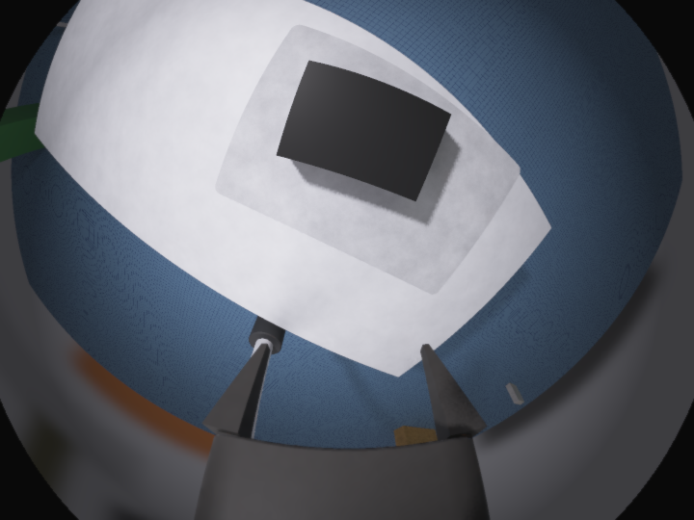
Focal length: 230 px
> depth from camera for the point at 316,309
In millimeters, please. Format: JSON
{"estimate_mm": 521}
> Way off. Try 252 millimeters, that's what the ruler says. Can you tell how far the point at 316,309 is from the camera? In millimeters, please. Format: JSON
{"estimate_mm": 252}
